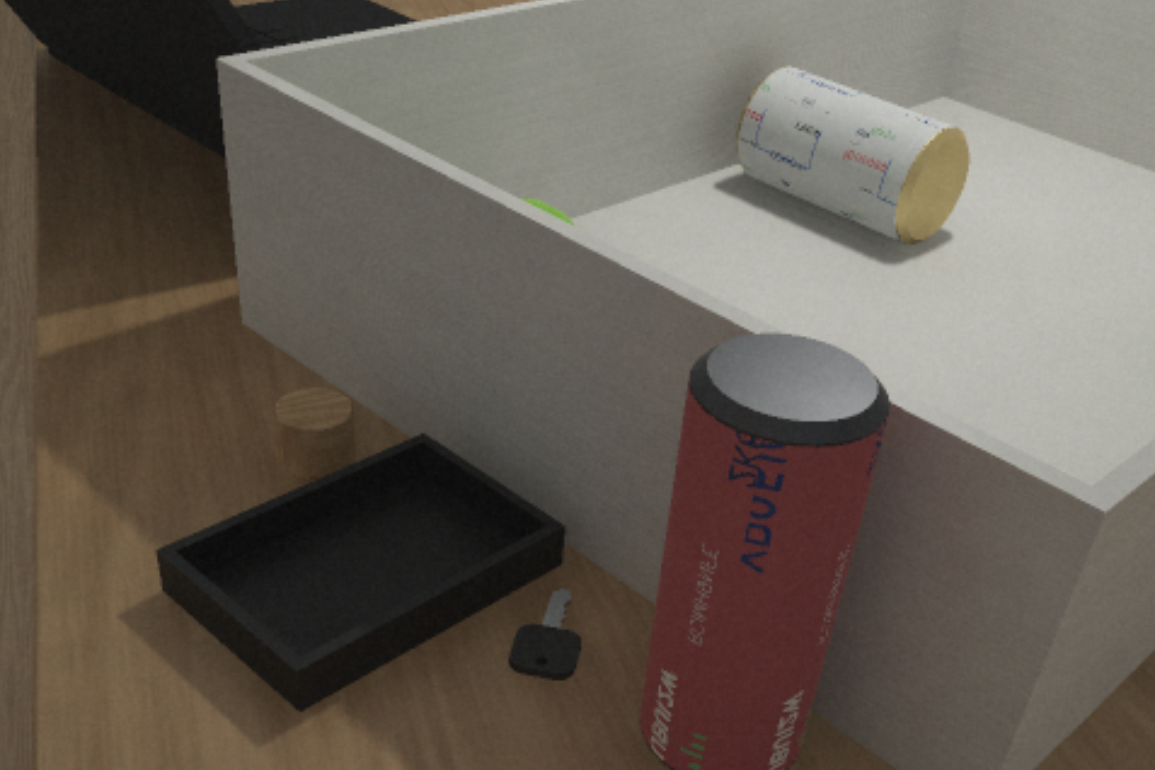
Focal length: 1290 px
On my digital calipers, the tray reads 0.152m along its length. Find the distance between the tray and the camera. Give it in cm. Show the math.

True span = 15.2 cm (your figure)
Opposite edges: (215, 638), (494, 481)
Span in pixels = sqrt((494 - 215)**2 + (638 - 481)**2) = 320 px
Distance from the camera = focal length * true span / span in pixels = 1290 * 15.2 / 320 = 61.3 cm
